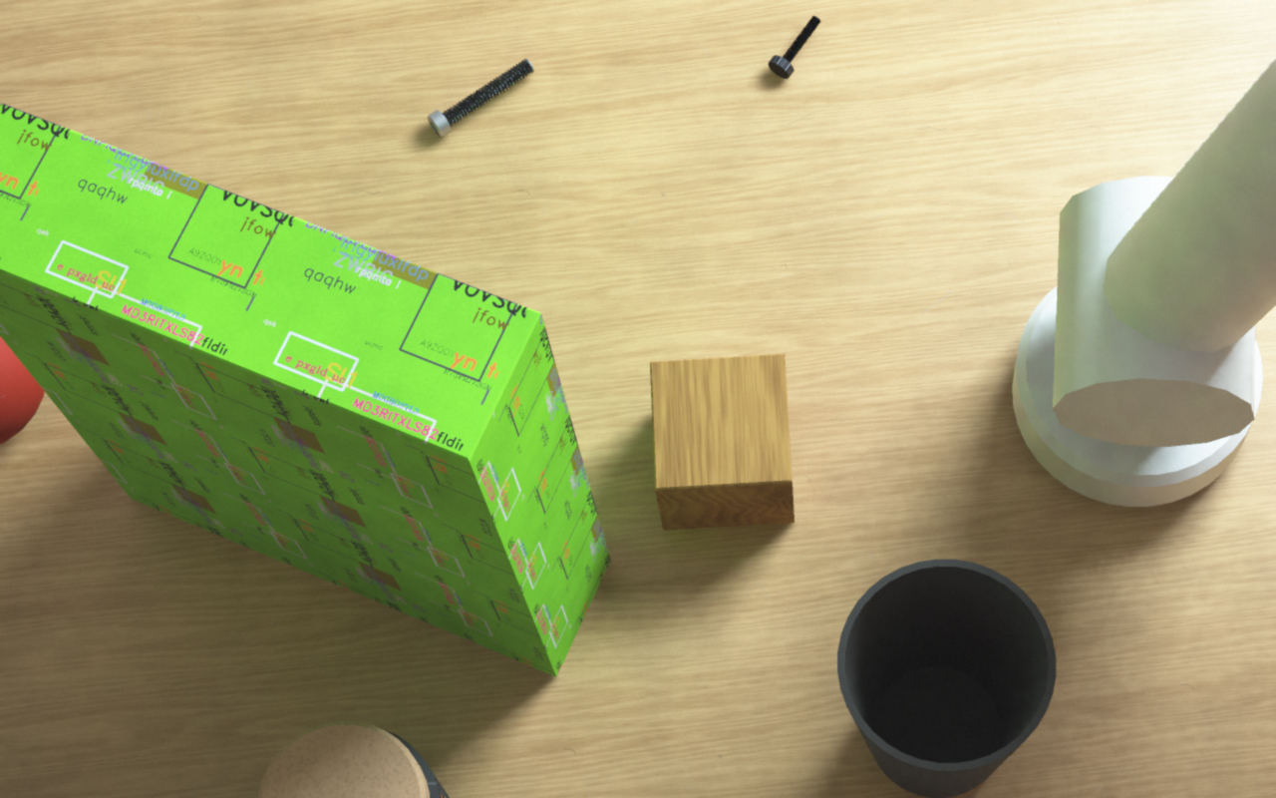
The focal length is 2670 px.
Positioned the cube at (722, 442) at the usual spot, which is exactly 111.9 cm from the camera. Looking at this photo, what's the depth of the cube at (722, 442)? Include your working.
Depth = 111.9 cm (from the question)
There's nothing to calculate: the depth is 111.9 cm.
